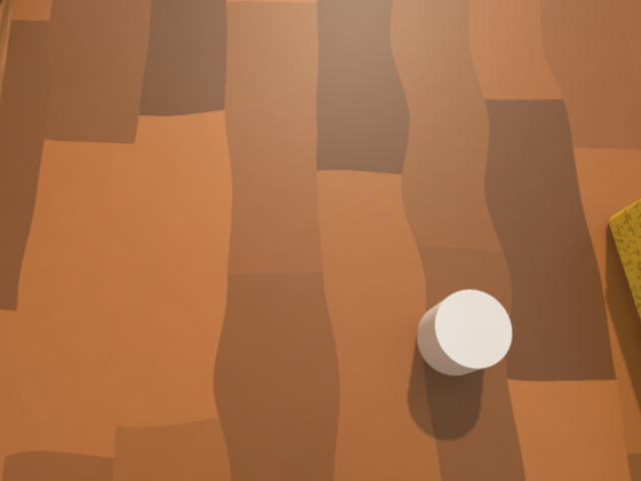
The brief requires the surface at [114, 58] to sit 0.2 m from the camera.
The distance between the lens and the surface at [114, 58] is 0.234 m.
